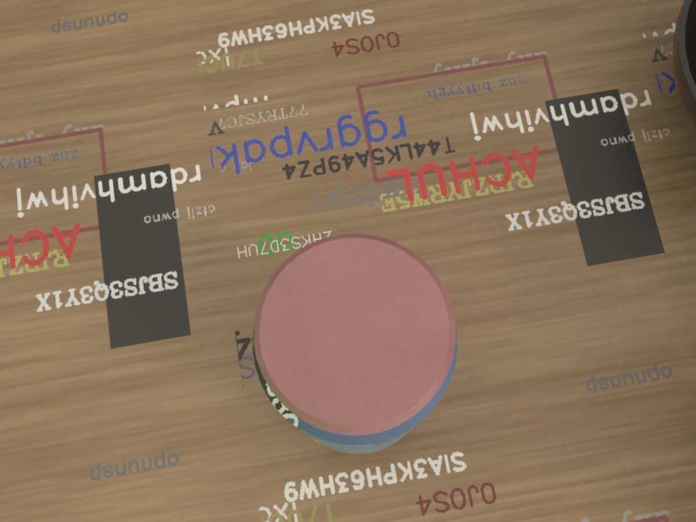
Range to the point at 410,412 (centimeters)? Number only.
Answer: 22.9
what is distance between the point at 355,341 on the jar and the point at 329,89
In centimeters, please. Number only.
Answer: 22
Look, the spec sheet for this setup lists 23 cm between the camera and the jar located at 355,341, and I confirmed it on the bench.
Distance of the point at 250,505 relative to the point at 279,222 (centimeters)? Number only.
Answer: 13.5
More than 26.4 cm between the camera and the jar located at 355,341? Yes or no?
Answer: no
